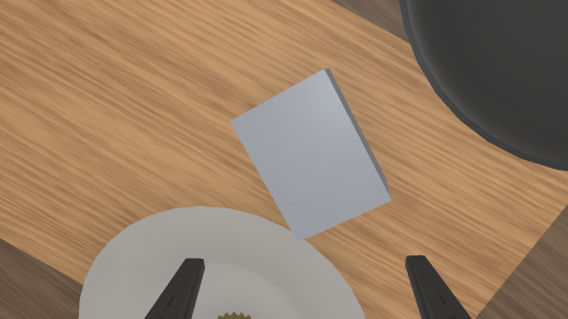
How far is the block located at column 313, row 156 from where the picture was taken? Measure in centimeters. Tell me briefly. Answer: 19.9 centimetres from the camera.
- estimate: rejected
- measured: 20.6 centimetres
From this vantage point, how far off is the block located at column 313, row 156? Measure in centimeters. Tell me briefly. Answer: Based on your figure, 20.6 centimetres.
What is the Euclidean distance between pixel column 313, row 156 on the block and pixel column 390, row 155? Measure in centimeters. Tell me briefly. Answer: 6 centimetres
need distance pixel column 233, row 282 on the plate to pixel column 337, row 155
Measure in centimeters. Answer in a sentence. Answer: It comes to 12.8 centimetres.
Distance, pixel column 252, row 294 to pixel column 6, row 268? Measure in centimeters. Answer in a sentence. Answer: I get 19.8 centimetres.
